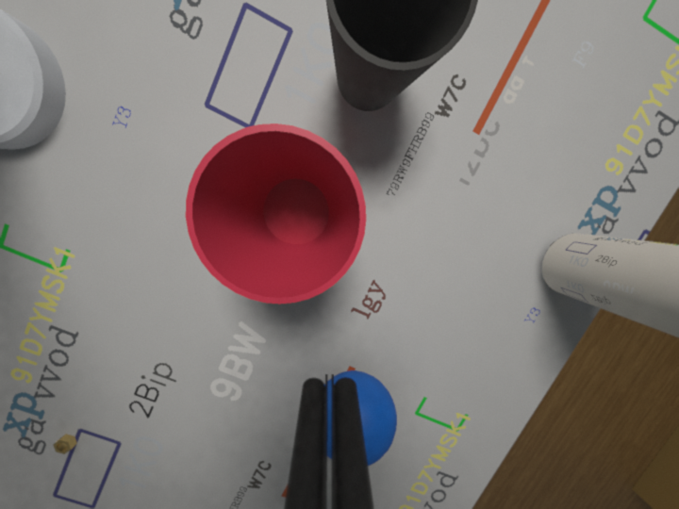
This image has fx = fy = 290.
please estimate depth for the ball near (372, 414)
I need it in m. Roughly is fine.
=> Around 0.2 m.
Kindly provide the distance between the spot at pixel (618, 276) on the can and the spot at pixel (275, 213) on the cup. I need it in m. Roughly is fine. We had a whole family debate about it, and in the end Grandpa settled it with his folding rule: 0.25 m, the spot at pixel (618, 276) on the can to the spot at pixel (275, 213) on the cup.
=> 0.25 m.
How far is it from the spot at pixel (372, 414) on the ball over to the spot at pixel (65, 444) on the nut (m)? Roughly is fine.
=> Around 0.29 m.
